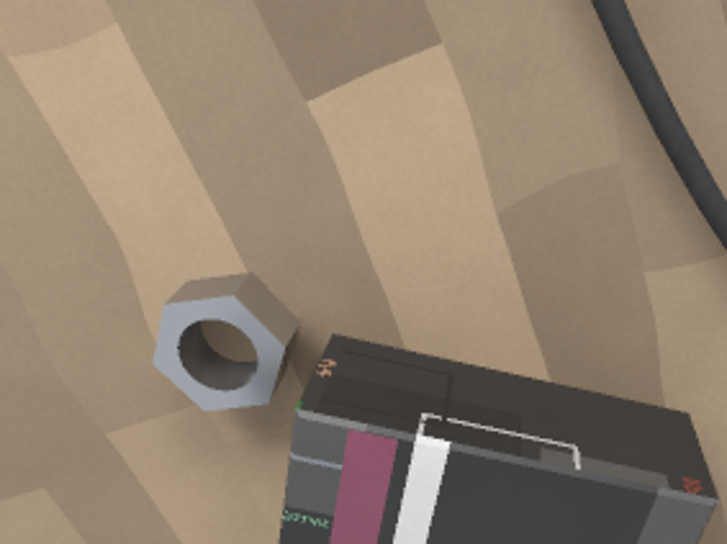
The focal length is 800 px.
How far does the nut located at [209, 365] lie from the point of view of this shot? Its depth is about 5.5 in.
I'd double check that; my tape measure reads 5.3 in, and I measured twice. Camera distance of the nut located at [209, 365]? The camera is 5.3 in from the nut located at [209, 365].
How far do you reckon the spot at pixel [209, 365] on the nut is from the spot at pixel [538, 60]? I get 2.7 in.
